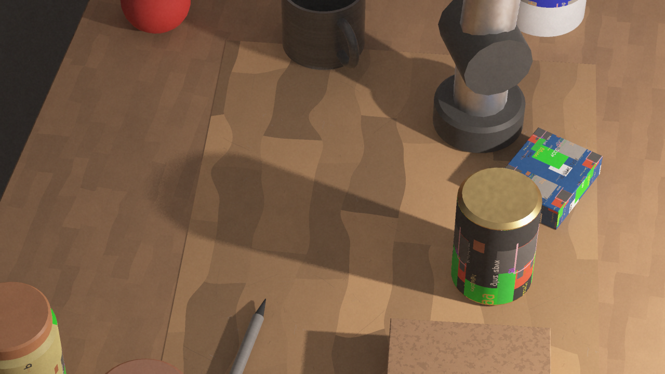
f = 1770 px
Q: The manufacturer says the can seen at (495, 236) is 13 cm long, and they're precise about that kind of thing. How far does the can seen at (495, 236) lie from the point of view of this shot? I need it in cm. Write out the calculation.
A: Actual size ≈ 13.0 cm (given)
Endpoints: (486, 304), (503, 168)
Size in the image = √((503 − 486)² + (304 − 168)²) = 137 px
Distance = focal length × actual size ÷ size in the image = 1770 × 13.0 ÷ 137 = 168.0 cm
